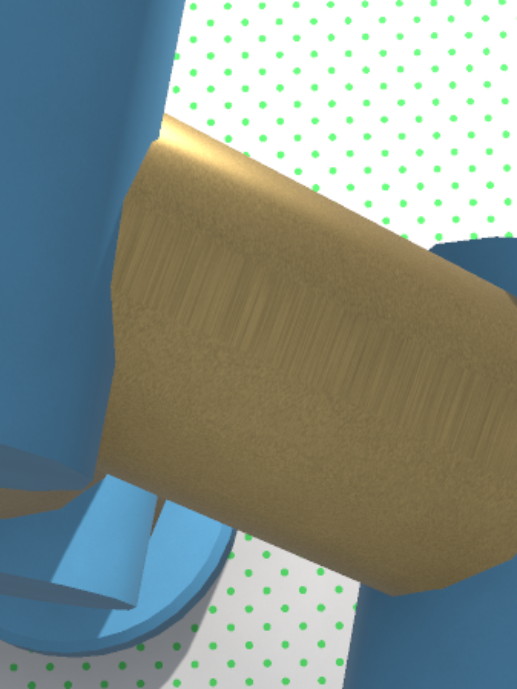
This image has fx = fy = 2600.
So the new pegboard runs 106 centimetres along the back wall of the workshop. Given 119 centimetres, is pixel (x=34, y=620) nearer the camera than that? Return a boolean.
true
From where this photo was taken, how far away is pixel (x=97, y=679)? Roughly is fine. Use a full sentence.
The camera depth at pixel (x=97, y=679) is 105 centimetres.
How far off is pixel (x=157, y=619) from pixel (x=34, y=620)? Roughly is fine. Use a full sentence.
The distance from pixel (x=34, y=620) to pixel (x=157, y=619) is 5 centimetres.
